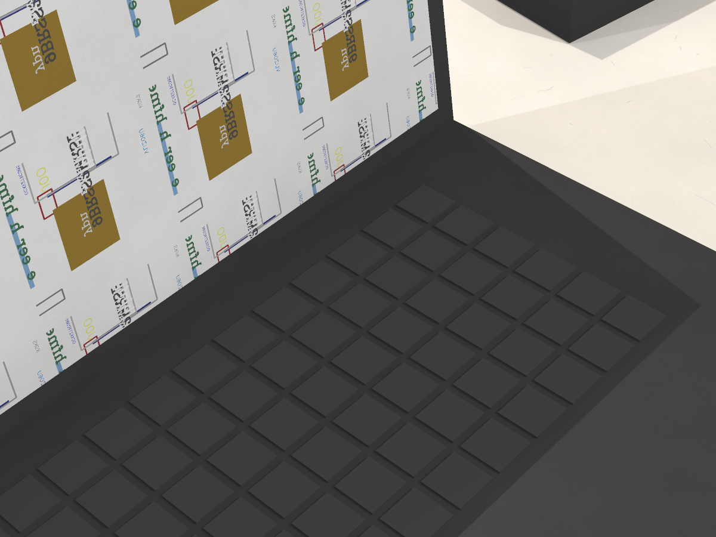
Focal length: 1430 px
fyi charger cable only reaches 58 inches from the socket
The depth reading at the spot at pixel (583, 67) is 25 inches.
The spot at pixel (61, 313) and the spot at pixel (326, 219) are 5 inches apart.
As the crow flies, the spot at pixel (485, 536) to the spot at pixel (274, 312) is 5 inches.
